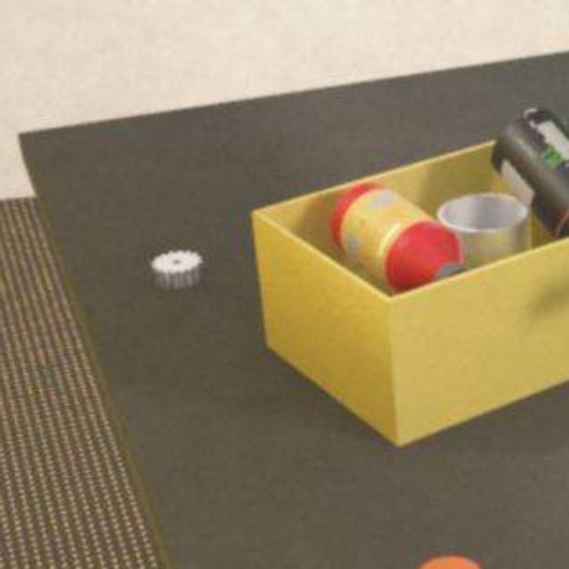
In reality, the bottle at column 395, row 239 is 0.06 meters wide.
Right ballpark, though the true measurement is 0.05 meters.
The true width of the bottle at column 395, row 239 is 0.05 meters.
